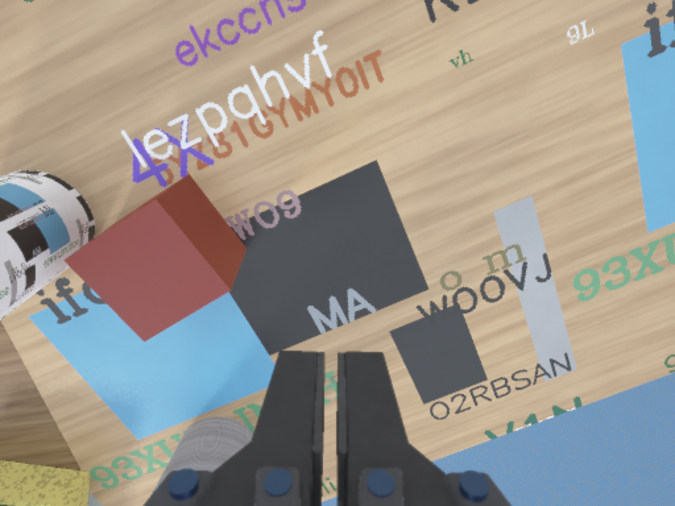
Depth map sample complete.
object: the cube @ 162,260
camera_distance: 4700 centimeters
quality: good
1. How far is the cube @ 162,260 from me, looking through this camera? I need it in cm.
That 4700 centimeters doesn't fit this picture. I'd estimate 18.1 centimeters.
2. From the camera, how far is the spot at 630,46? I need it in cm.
~20.6 centimeters
